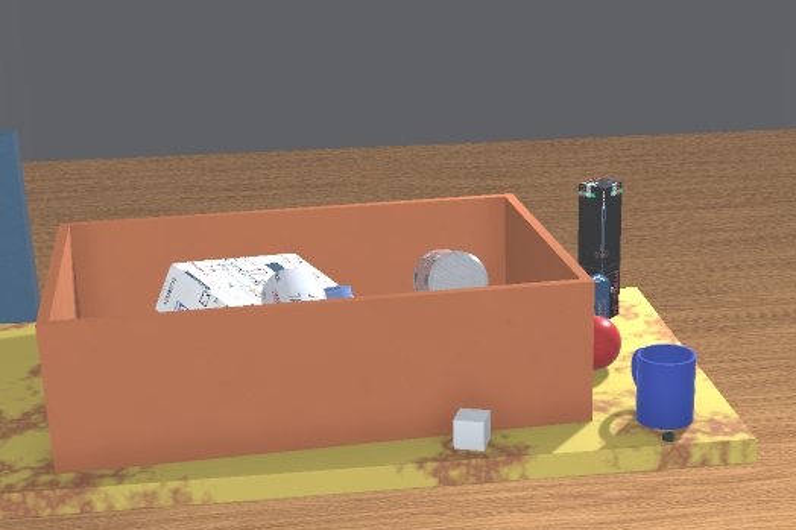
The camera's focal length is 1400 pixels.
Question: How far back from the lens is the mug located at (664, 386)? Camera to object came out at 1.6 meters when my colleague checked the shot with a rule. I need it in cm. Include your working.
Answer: Depth ≈ 160.0 cm, as given
So the depth is 160.0 cm.
